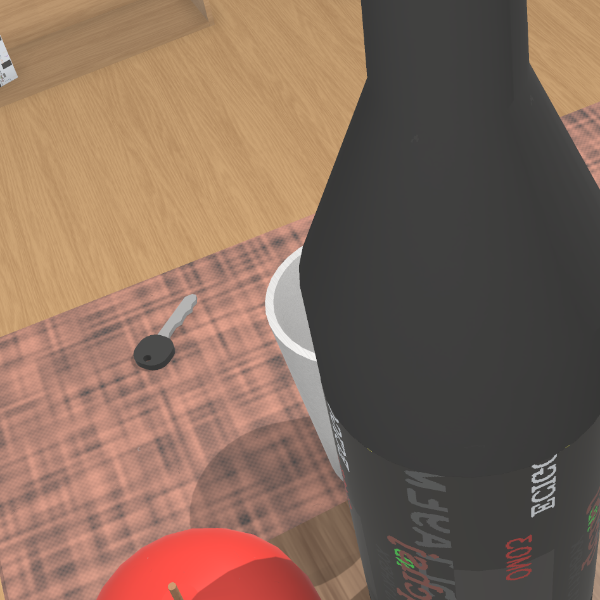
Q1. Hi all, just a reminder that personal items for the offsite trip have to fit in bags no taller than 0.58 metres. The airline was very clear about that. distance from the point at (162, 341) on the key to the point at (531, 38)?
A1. 1.468 metres

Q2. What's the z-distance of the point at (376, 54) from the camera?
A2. 0.193 metres

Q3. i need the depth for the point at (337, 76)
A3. 1.81 metres

